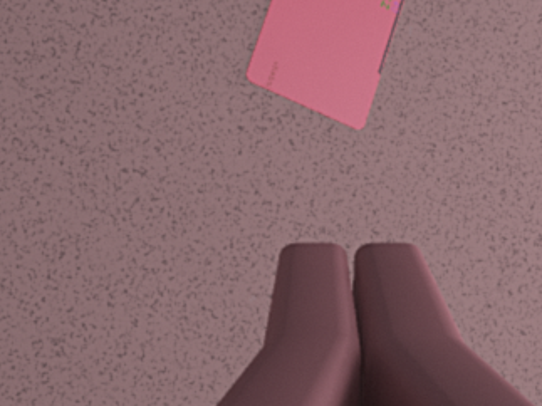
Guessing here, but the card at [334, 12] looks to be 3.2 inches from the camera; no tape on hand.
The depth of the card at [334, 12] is 14.4 inches.
